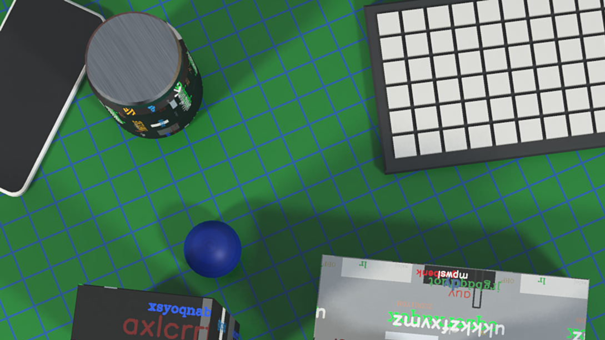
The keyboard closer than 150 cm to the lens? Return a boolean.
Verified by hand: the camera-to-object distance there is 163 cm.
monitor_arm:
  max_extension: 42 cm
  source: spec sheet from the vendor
False.
